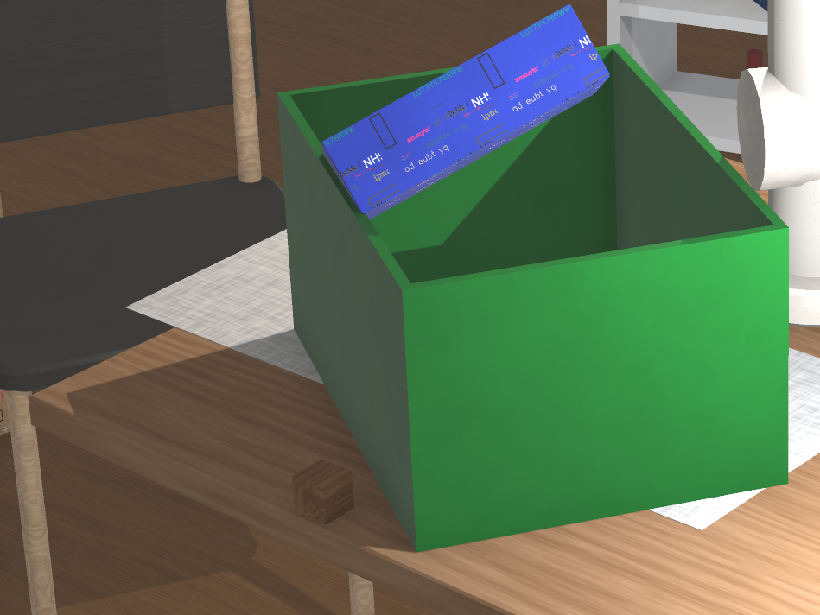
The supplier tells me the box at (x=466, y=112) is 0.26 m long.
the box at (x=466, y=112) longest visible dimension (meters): 0.26
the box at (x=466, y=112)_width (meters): 0.08
